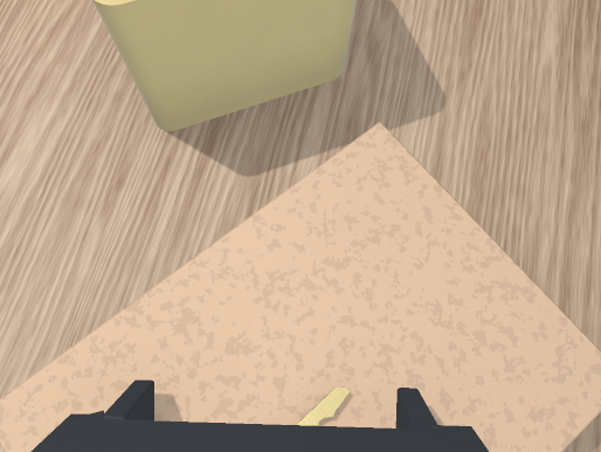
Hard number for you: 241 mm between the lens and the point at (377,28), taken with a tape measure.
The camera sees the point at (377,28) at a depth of 241 mm.
